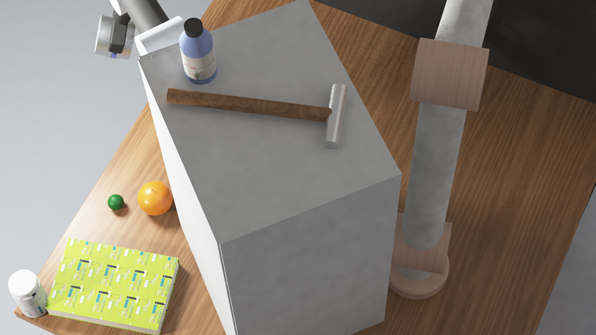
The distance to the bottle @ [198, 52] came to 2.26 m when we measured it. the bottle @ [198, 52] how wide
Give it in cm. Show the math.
Distance ≈ 226.0 cm (given)
Edge pixels: (181, 54), (213, 48)
Size in the image = √((213 − 181)² + (54 − 48)²) = 33 px
Focal length ≈ 1120 px
Actual size = distance × size in the image / focal length = 226.0 × 33 / 1120 = 6.7 cm
